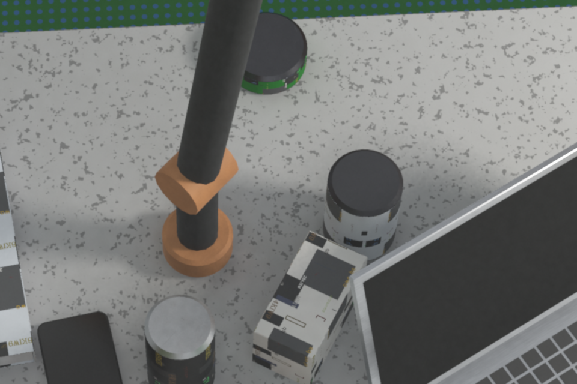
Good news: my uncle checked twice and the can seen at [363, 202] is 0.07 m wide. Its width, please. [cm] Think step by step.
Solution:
Actual size ≈ 7.0 cm (given)
There's nothing to calculate: the width is 7.0 cm.
